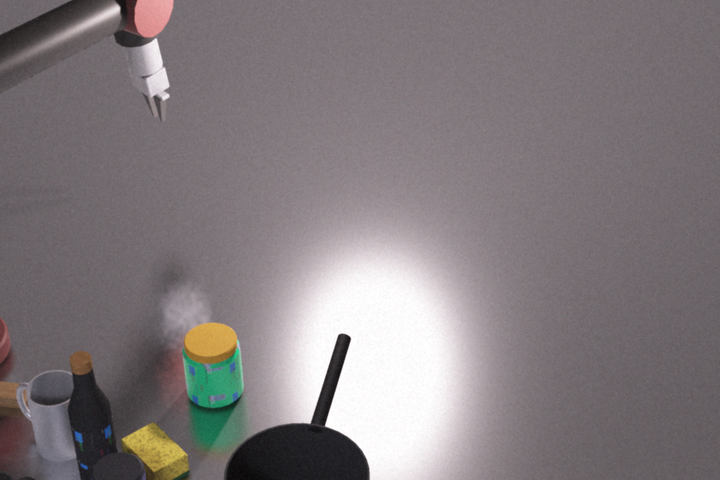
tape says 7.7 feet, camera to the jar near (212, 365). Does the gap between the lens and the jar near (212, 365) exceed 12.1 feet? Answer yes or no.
no

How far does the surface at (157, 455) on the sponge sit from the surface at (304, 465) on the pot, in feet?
0.7 feet

